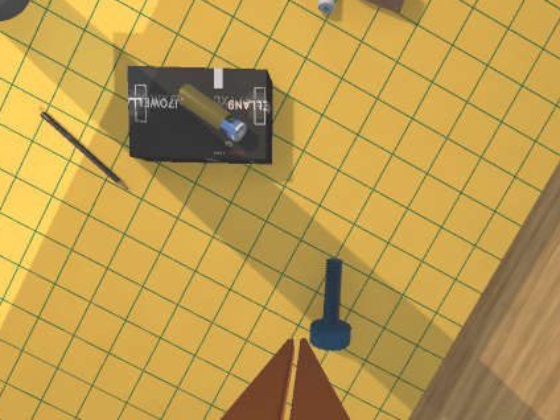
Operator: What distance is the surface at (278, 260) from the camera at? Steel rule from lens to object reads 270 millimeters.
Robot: 270 millimeters
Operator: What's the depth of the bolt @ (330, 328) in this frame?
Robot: 238 millimeters
